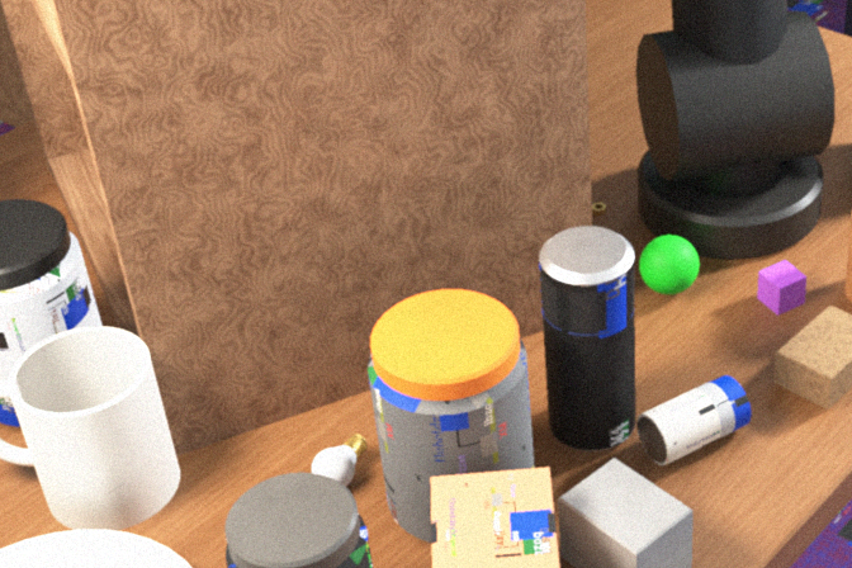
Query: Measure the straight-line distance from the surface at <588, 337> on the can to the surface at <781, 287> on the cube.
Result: 0.194 meters.
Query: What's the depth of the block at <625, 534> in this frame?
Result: 0.816 meters.
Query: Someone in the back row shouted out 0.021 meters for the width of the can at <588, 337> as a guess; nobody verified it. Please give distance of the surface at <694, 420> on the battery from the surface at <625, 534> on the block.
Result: 0.116 meters.
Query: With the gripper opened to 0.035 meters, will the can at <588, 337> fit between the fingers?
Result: No.
